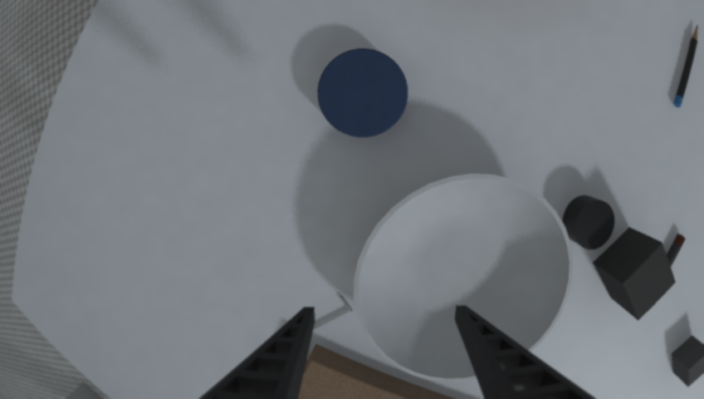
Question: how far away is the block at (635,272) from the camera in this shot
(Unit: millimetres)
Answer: around 202mm

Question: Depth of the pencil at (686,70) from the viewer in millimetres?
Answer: around 204mm

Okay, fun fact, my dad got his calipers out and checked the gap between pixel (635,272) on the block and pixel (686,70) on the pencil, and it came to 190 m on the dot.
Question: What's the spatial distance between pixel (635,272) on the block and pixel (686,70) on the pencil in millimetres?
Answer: I think there's been a mix-up: it looks like 186mm, not 190 m.

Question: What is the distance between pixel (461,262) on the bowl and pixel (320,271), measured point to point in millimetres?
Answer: around 104mm

